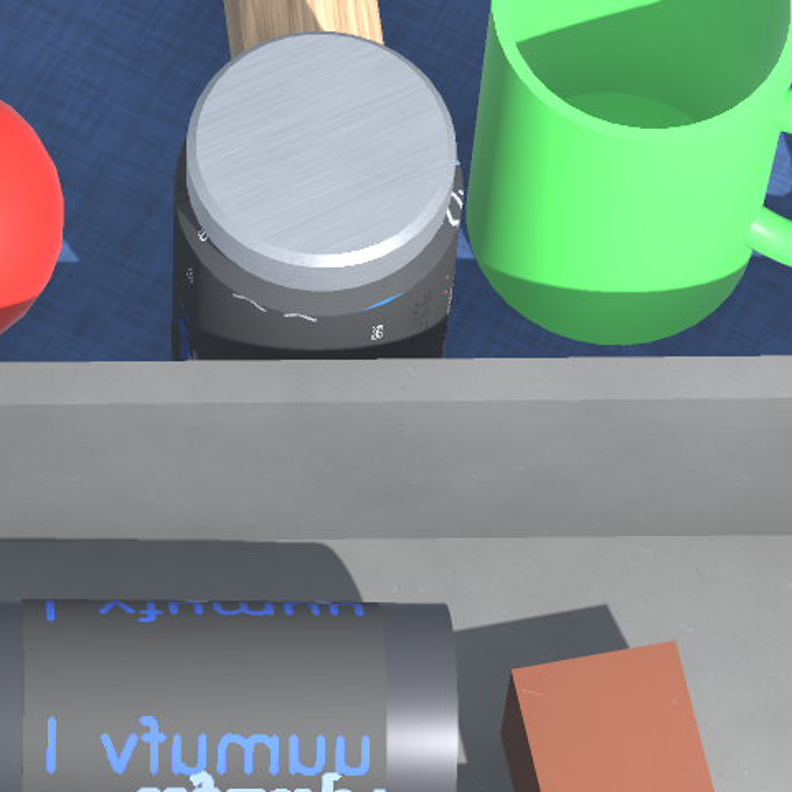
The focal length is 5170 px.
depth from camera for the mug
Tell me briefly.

The camera is 114.9 centimetres from the mug.

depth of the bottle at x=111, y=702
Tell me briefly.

109 centimetres from the camera.

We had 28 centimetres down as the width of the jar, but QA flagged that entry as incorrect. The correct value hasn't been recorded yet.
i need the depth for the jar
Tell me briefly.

Somewhere near 111.2 centimetres.

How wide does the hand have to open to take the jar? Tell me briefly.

My estimate is 6.3 centimetres.

